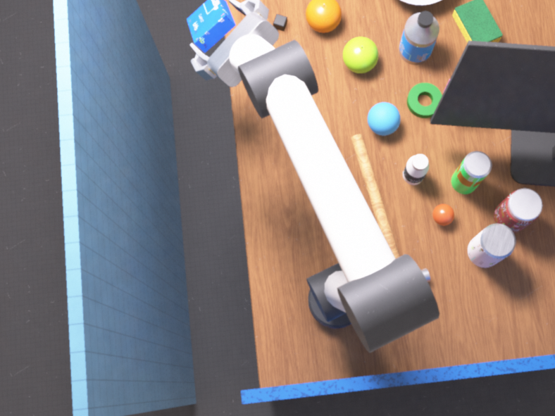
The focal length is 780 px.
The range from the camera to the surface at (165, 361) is 1680 millimetres.
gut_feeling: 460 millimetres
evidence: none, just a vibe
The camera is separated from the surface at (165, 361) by 1680 millimetres.
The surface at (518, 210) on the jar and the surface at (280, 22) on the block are 627 millimetres apart.
